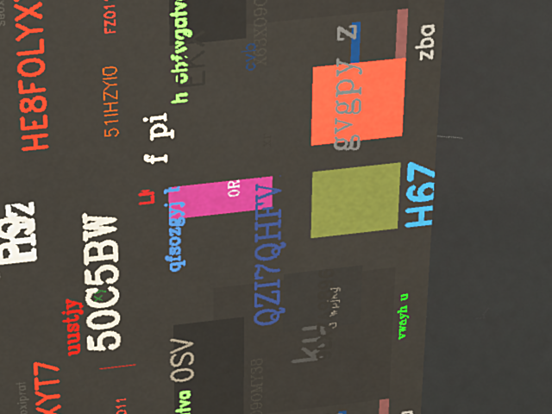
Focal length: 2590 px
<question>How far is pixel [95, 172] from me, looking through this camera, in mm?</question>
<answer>about 359 millimetres</answer>
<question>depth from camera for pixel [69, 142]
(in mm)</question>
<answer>about 355 millimetres</answer>
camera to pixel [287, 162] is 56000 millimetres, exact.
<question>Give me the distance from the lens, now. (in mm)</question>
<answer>I think there's been a mix-up: it looks like 365 millimetres, not 56000 millimetres.</answer>
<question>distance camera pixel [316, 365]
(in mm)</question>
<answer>about 388 millimetres</answer>
